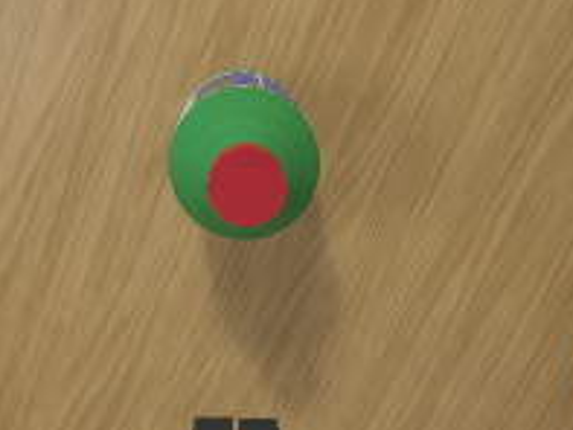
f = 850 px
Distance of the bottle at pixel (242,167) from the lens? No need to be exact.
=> About 32 cm
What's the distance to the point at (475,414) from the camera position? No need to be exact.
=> About 51 cm
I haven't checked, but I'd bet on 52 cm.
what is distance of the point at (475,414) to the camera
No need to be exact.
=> About 51 cm
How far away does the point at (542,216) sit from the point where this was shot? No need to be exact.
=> About 48 cm
